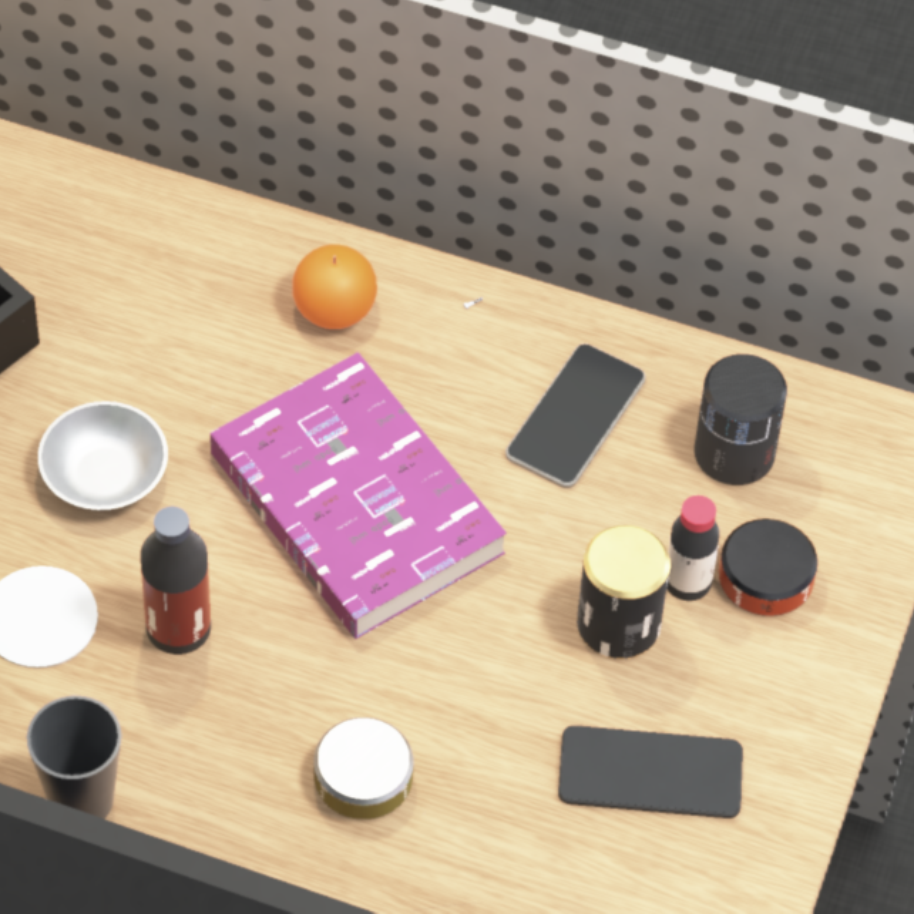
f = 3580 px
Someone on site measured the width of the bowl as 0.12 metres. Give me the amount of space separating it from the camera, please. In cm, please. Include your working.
Physical size ~ 12.0 cm (as stated)
Opposite edges: (39, 455), (167, 455)
Apparent size = 167 - 39 = 128 px
Distance = focal length * physical size / apparent size = 3580 * 12.0 / 128 = 335.6 cm
